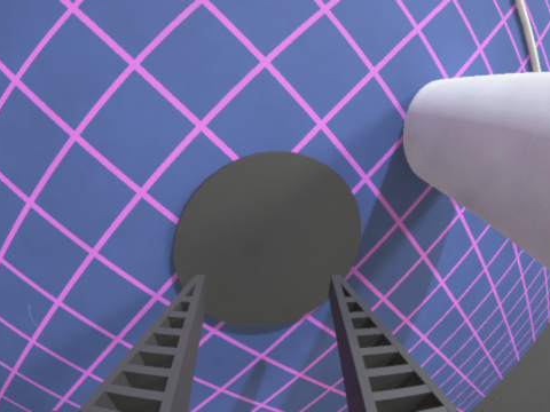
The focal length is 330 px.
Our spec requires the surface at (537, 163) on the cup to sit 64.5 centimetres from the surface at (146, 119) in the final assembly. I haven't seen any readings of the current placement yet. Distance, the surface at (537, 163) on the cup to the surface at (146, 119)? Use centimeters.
14.3 centimetres

